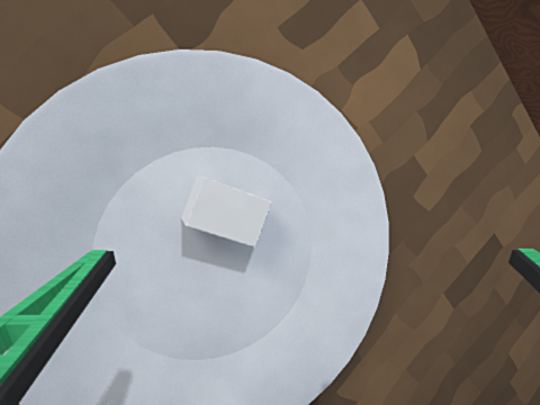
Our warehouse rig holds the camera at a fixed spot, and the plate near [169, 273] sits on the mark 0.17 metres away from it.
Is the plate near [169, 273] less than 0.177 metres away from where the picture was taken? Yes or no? yes
